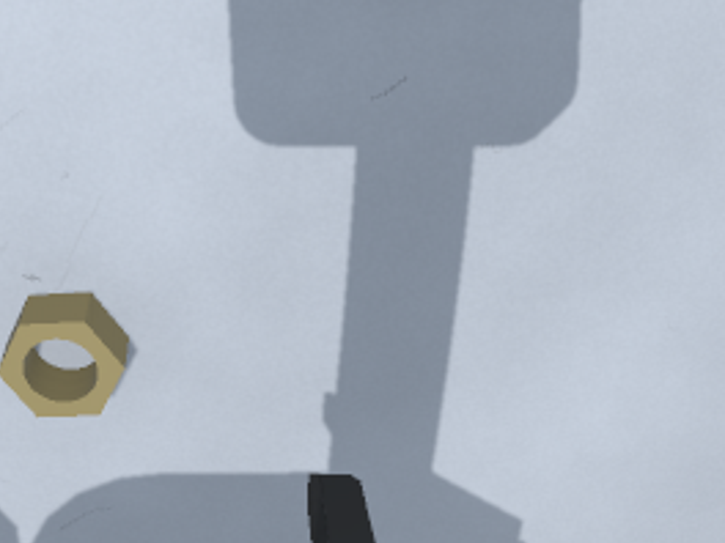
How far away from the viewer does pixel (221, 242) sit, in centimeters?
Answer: 15 cm
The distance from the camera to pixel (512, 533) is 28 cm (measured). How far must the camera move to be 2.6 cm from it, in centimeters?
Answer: 25.4 cm
